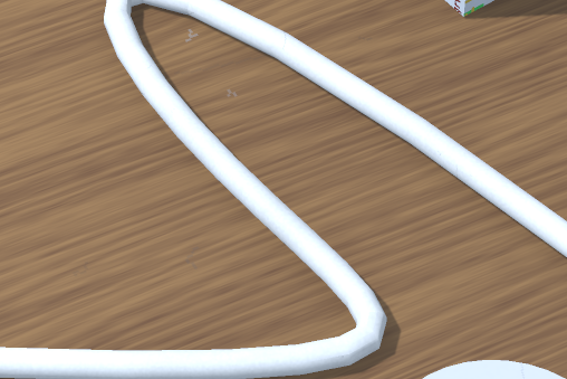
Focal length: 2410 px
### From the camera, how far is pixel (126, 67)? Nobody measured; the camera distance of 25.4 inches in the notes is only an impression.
approximately 22.2 inches

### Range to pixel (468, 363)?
approximately 11.9 inches

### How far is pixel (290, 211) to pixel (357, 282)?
approximately 1 inch

